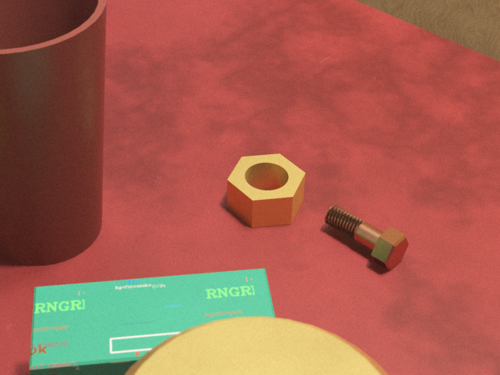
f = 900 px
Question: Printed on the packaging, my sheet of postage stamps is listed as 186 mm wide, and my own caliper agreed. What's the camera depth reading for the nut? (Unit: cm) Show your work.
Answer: Actual span ≈ 3.6 cm
Edges: (227, 190), (303, 190)
Span in the image = 303 − 227 = 76 px
Distance from the camera = focal length × actual span / span in the image = 900 × 3.6 / 76 = 42.6 cm
